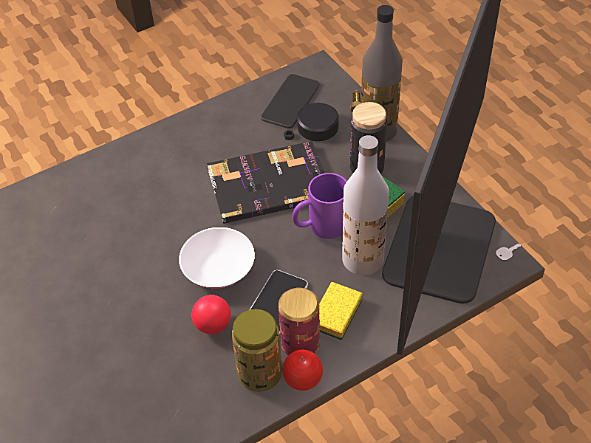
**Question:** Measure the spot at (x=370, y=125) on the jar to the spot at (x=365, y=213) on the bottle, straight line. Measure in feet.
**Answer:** 0.8

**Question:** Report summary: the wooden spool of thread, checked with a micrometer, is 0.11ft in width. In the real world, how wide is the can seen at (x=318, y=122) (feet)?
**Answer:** 0.3

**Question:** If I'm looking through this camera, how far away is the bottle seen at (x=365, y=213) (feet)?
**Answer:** 5

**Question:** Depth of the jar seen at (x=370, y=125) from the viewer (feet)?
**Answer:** 5.5

